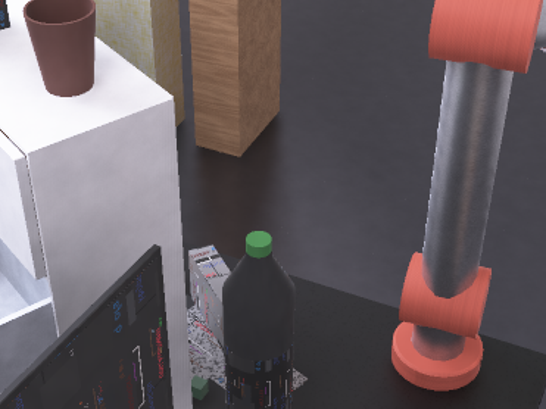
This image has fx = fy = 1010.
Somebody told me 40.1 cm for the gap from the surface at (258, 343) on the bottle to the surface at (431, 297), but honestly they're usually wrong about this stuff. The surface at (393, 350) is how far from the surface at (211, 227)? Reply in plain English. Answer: The surface at (211, 227) and the surface at (393, 350) are 179.6 cm apart.
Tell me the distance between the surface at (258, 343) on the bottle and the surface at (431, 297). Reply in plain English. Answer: Measured point to point, the surface at (258, 343) on the bottle and the surface at (431, 297) are 25.9 cm apart.
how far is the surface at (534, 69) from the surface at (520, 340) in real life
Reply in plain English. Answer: The Euclidean distance from the surface at (520, 340) to the surface at (534, 69) measures 151.7 cm.
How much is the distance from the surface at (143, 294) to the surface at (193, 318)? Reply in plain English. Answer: The vector from the surface at (143, 294) to the surface at (193, 318) has a length of 51.3 cm.
